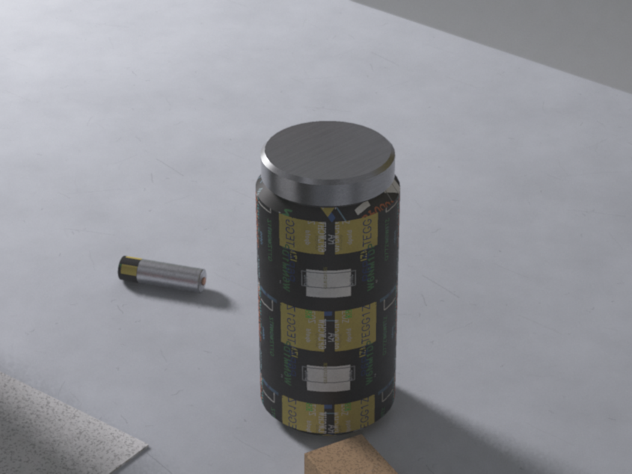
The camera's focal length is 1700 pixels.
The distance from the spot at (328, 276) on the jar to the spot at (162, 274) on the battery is 19 centimetres.
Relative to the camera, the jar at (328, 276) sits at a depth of 81 centimetres.
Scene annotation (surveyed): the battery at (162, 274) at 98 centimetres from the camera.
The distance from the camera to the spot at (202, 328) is 95 centimetres.
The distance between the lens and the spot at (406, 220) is 105 centimetres.
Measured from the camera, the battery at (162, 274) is 98 centimetres away.
